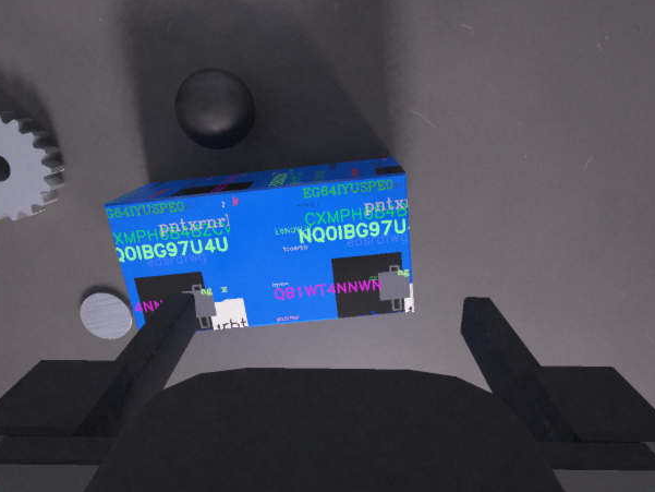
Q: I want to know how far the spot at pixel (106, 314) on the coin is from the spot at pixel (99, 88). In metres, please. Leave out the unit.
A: 0.1
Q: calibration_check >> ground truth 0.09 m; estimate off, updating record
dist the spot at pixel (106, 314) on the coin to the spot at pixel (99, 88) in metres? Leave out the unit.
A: 0.09
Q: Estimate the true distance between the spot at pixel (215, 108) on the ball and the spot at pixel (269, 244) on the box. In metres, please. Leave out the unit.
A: 0.045
